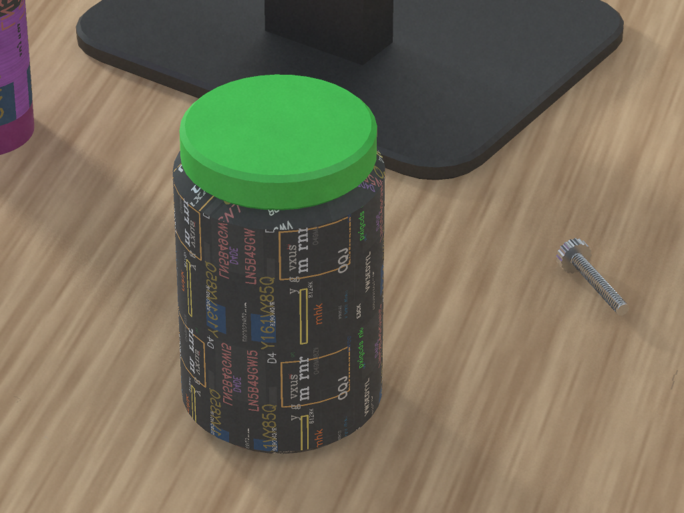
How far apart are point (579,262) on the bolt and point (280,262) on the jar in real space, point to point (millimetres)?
189 millimetres

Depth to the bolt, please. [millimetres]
1134 millimetres

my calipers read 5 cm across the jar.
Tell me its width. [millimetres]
50 millimetres

